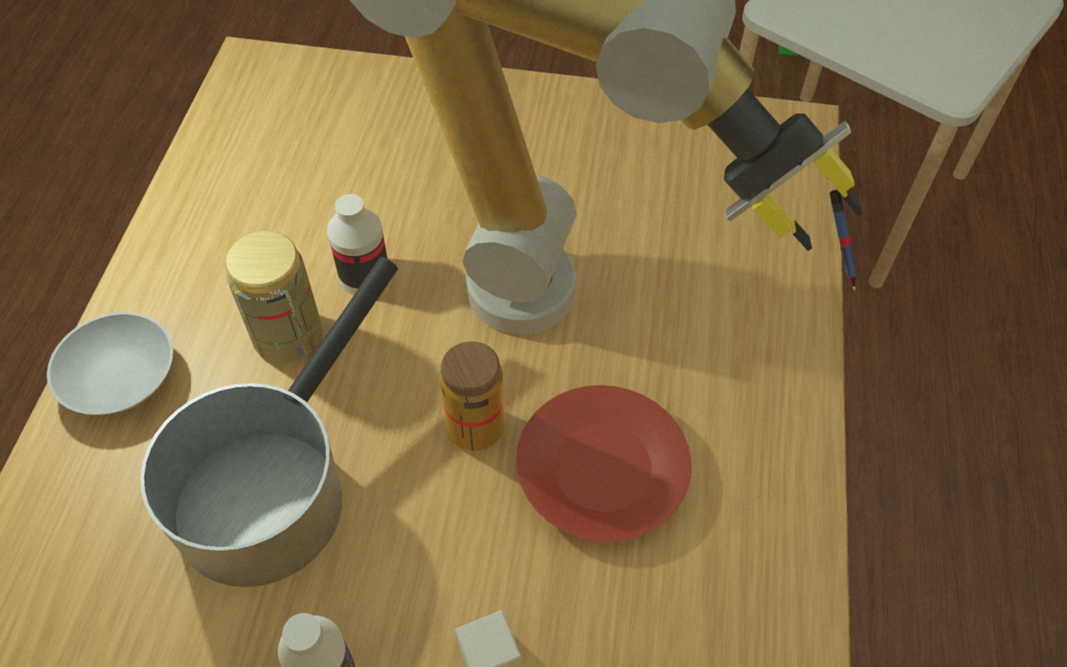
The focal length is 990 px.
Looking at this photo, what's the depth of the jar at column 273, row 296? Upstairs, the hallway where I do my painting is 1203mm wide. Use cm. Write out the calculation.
Physical size ≈ 7.3 cm
Edges: (239, 308), (309, 285)
Apparent size = √((309 − 239)² + (308 − 285)²) = 74 px
Distance from the camera = focal length × physical size ÷ apparent size = 990 × 7.3 ÷ 74 = 97.7 cm
